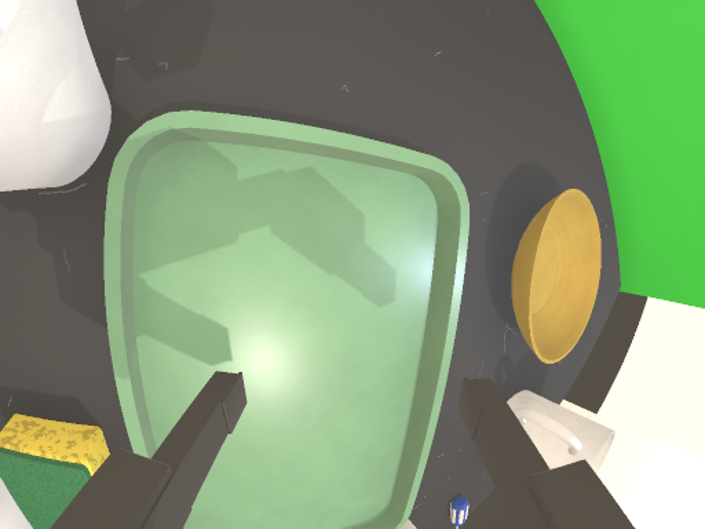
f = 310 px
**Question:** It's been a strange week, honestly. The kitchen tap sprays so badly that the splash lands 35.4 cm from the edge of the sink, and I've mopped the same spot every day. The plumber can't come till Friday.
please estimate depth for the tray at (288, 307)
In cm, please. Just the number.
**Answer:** 14.5

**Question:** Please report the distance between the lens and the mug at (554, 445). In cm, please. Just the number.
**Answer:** 18.4

